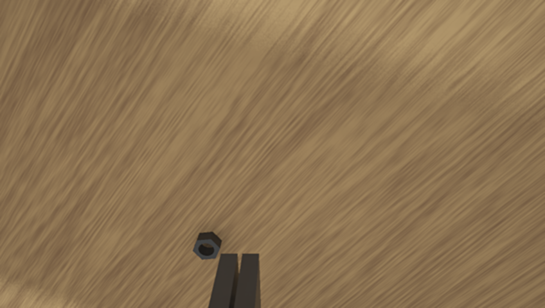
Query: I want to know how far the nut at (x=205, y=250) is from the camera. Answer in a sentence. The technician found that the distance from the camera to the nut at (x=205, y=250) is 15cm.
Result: Along the camera's viewing axis, the nut at (x=205, y=250) is 15cm out.
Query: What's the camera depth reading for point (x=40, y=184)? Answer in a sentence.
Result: Along the camera's viewing axis, point (x=40, y=184) is 14.1cm out.
